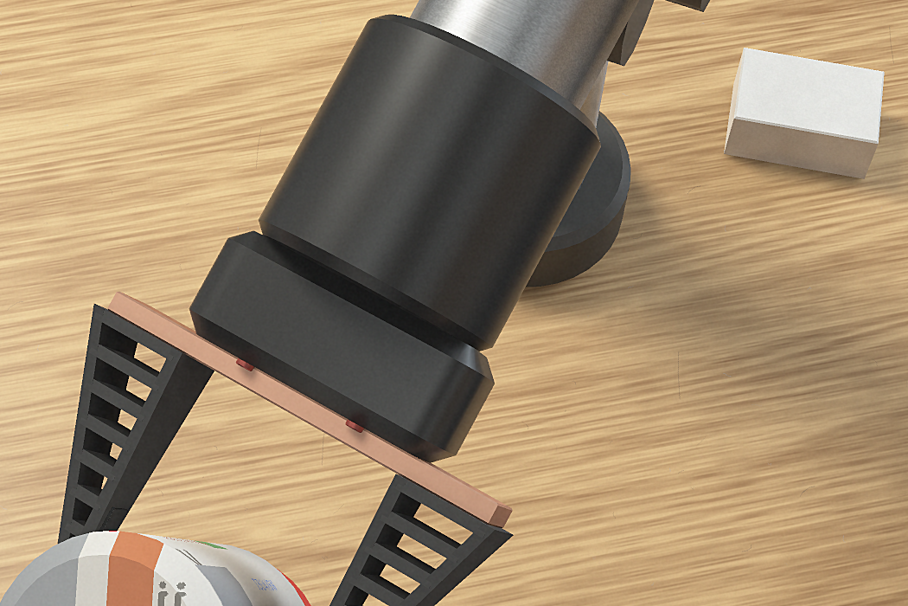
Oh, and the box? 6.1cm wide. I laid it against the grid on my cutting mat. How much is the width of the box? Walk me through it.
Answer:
Real span: about 6.1 cm, as given
There's nothing to calculate: the width is 6.1 cm.
